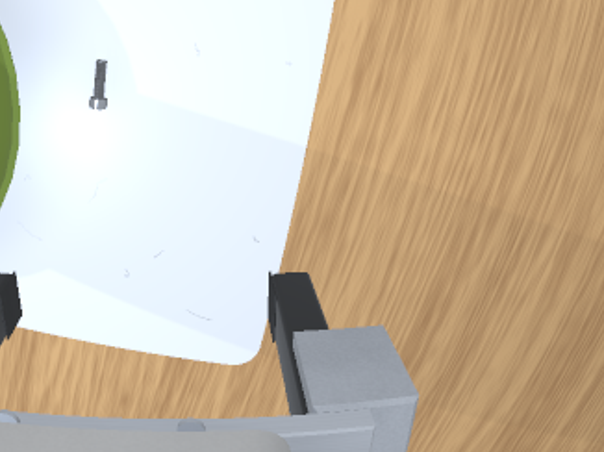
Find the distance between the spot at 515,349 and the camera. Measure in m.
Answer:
0.317 m
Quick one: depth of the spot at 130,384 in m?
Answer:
0.292 m
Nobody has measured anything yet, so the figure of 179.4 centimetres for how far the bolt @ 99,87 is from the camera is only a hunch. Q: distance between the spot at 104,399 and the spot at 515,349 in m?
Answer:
0.228 m
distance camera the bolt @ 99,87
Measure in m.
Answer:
0.224 m
